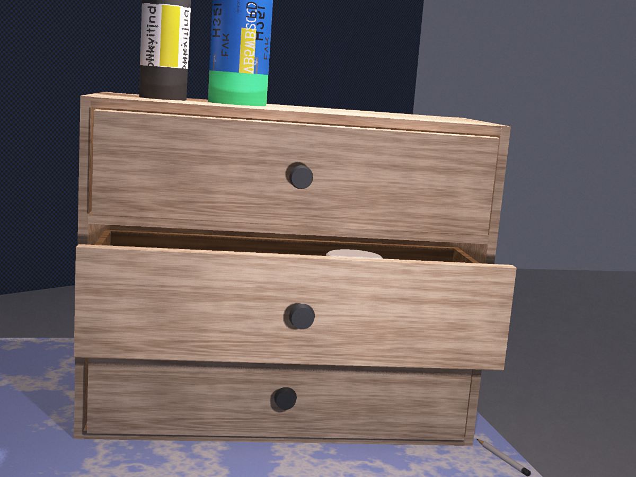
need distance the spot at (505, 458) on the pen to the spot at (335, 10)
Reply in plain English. The spot at (505, 458) on the pen and the spot at (335, 10) are 5135 millimetres apart.
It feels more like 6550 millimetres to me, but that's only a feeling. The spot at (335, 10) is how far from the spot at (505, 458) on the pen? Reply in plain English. The direct distance between the spot at (505, 458) on the pen and the spot at (335, 10) works out to 5135 millimetres.
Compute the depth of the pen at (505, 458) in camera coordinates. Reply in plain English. The depth at the pen at (505, 458) is 1029 millimetres.
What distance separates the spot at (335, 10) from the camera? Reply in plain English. The range from the camera to the spot at (335, 10) is 5794 millimetres.
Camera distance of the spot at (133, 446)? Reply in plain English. Seen from the camera, the spot at (133, 446) lies at a depth of 996 millimetres.
